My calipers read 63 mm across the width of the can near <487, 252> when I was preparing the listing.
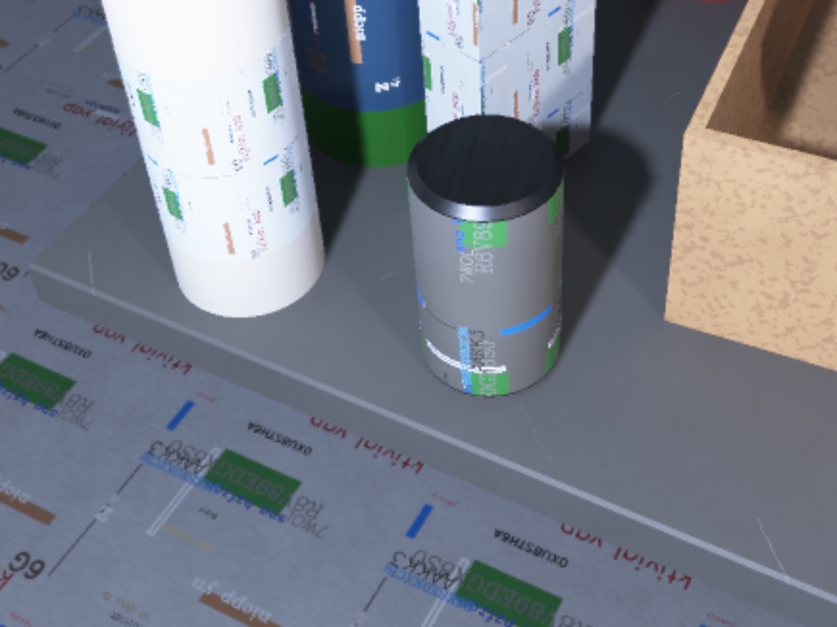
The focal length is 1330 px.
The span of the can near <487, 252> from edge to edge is 63 mm.
